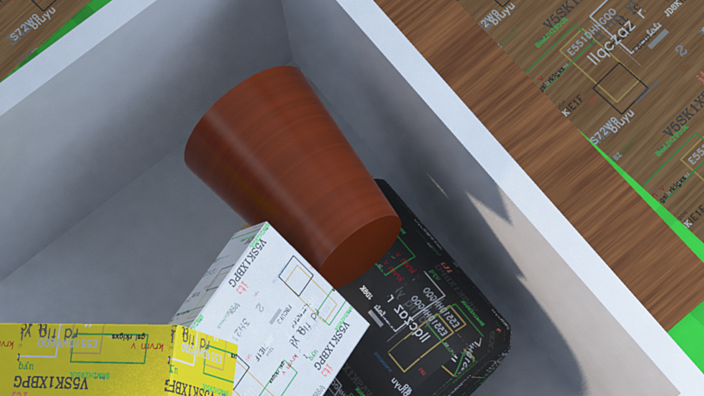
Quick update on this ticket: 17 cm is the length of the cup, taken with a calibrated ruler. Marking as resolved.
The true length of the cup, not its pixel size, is 17 cm.
